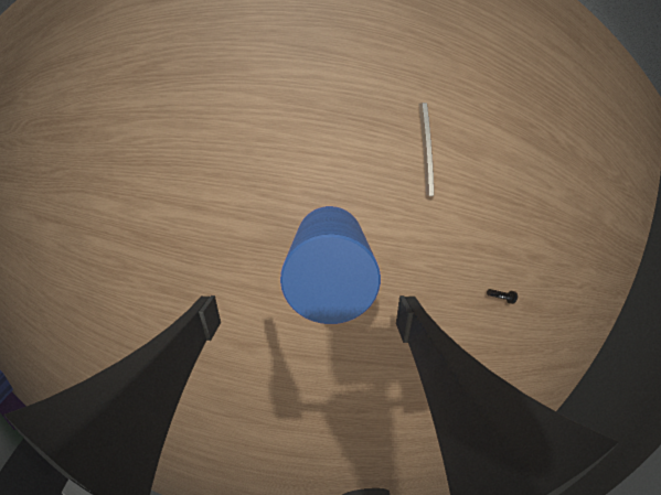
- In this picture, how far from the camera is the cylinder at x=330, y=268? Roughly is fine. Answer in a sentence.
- It's about 11 centimetres away.
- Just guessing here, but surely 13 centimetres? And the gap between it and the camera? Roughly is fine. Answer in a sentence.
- The depth is 11 centimetres.
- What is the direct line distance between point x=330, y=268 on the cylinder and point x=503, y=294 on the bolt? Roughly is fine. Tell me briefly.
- ~16 centimetres
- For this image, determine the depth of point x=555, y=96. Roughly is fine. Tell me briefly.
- 14 centimetres or so.
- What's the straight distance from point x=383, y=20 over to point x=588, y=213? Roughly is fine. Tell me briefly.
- Somewhere around 25 centimetres.
